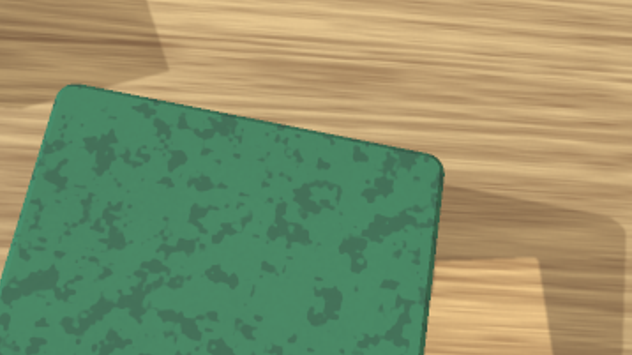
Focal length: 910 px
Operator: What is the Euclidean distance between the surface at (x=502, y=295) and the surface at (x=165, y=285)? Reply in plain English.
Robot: Close to 63 millimetres.
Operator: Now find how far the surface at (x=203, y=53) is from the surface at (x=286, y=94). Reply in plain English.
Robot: About 17 millimetres apart.
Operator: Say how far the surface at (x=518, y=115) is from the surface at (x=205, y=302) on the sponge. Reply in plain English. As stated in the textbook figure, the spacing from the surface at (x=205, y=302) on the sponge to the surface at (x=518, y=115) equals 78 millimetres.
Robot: Straight line: 78 millimetres.
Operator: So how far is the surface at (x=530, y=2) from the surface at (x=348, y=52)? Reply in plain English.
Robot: 40 millimetres
